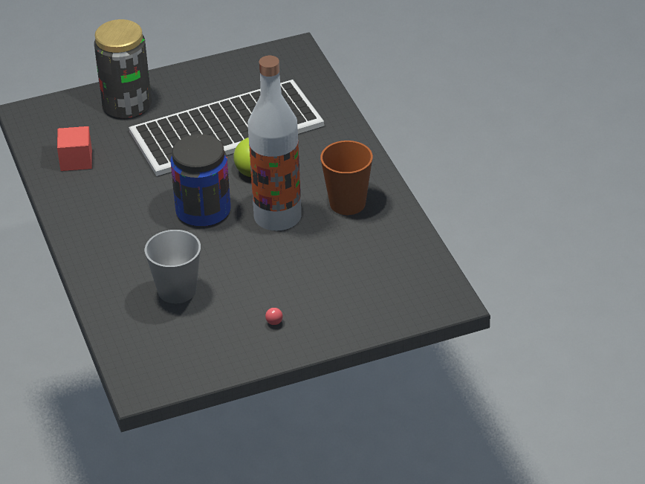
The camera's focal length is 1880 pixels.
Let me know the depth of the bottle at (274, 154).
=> 2.87 m.
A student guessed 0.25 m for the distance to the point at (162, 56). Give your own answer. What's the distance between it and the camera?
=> 4.68 m.
